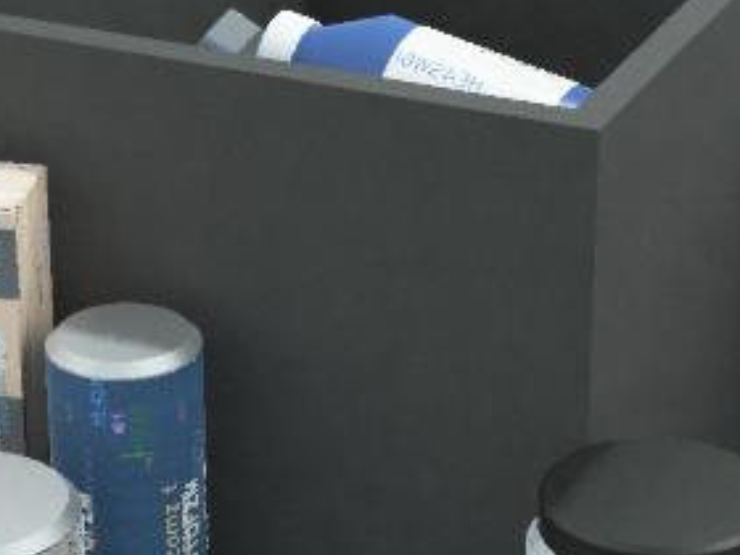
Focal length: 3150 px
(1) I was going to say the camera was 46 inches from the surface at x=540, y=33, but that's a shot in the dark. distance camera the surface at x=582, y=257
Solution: 39.9 inches
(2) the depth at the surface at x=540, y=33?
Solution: 56.3 inches
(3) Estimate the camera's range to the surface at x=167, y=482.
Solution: 41.6 inches
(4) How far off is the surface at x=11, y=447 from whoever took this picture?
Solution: 42.4 inches
